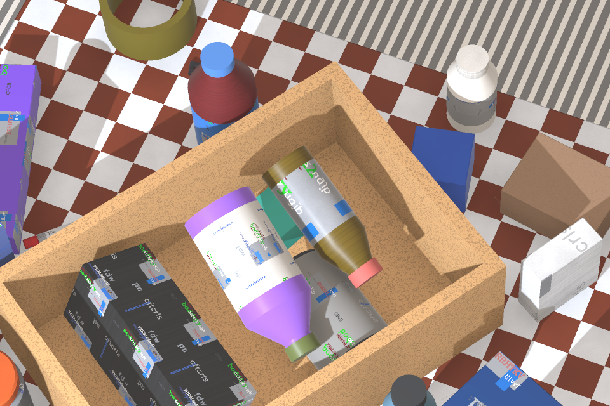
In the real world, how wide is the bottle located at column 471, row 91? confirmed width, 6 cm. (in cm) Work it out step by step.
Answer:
Real span = 6.0 cm (as stated)
Answer: 6.0 cm
